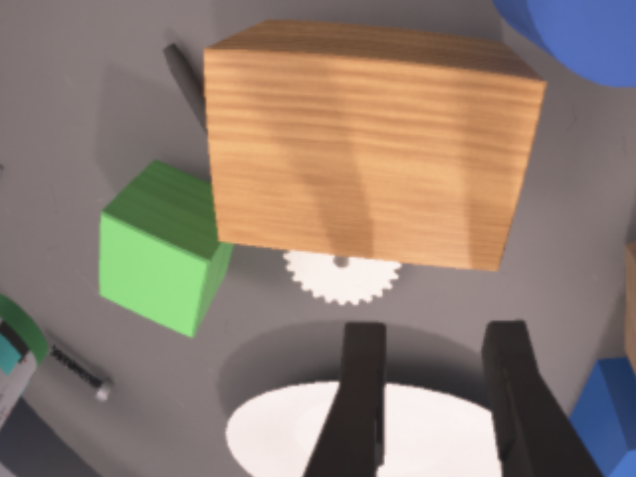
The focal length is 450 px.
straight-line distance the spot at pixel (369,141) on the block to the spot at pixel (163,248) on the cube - 7.4 cm.
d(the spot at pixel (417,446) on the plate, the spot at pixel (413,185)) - 19.3 cm.
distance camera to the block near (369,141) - 9.1 cm.
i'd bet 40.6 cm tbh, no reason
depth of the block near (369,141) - 9.1 cm.
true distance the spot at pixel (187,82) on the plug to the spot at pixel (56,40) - 6.2 cm.
